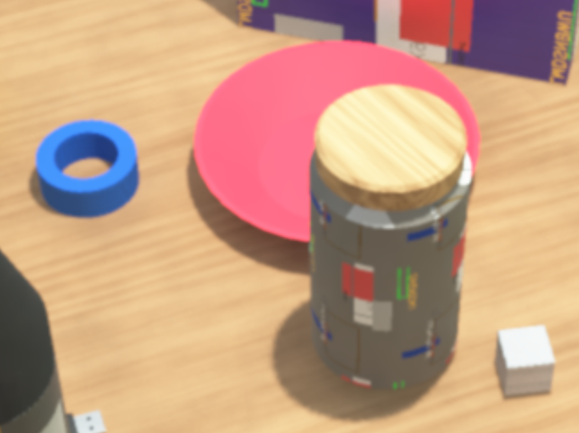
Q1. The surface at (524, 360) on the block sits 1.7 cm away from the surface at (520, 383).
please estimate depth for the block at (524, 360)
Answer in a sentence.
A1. That's 101.1 cm.

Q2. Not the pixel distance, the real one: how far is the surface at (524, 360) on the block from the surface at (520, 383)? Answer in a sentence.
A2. That's given as 1.7 cm.

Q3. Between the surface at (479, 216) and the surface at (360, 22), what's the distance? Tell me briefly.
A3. 17.4 cm

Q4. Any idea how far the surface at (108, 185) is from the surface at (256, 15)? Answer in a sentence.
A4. I get 19.3 cm.

